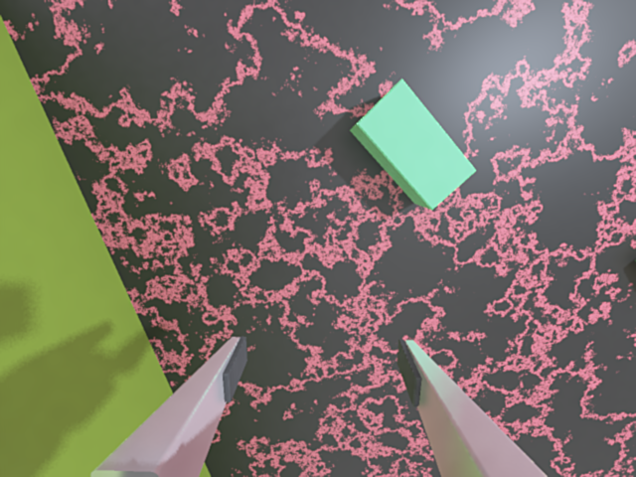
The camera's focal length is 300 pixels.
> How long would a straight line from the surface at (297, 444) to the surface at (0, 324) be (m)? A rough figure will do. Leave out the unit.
0.38
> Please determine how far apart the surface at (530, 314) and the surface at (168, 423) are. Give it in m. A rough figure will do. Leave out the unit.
0.45
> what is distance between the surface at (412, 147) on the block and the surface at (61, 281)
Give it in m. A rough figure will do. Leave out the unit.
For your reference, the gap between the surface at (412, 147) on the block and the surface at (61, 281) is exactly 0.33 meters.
0.33
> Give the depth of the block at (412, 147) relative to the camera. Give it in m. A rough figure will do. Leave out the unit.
0.26
